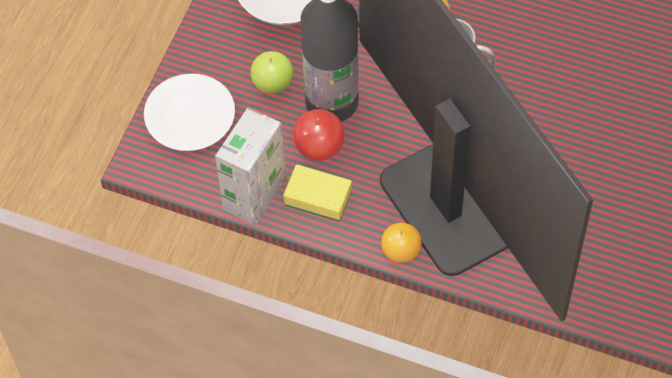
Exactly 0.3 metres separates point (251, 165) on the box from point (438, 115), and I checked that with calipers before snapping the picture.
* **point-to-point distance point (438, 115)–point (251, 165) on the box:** 0.3 metres
